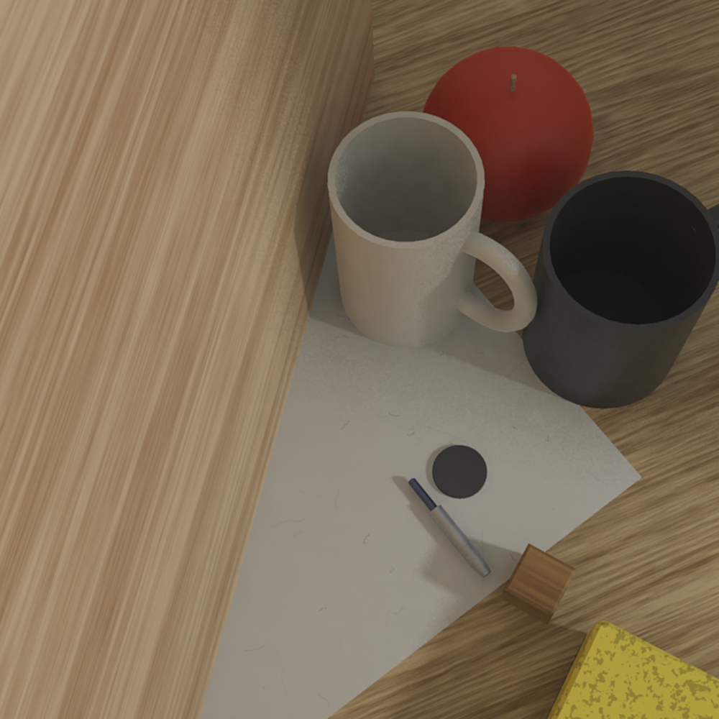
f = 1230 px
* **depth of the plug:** 55.7 cm
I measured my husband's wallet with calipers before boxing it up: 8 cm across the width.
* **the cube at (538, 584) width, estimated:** 2.3 cm
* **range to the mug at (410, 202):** 59.1 cm
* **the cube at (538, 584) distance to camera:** 53 cm
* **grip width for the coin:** 2.5 cm
